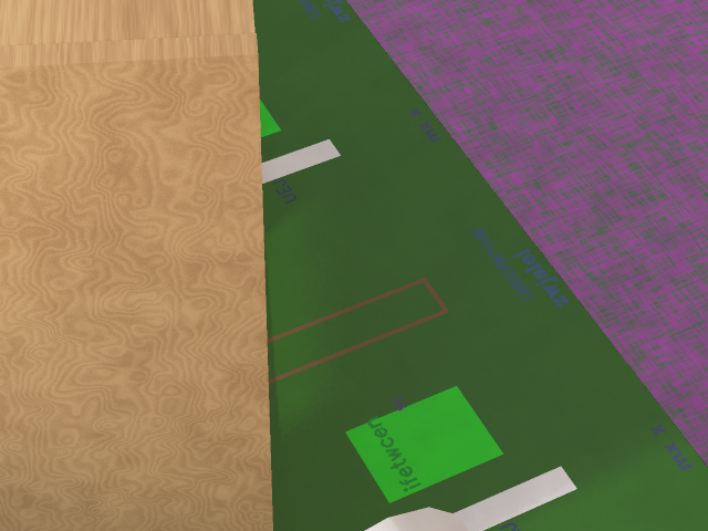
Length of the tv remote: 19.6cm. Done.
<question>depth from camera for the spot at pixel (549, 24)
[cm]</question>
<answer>approximately 273.3cm</answer>
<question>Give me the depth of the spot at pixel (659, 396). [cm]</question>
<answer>approximately 225.8cm</answer>
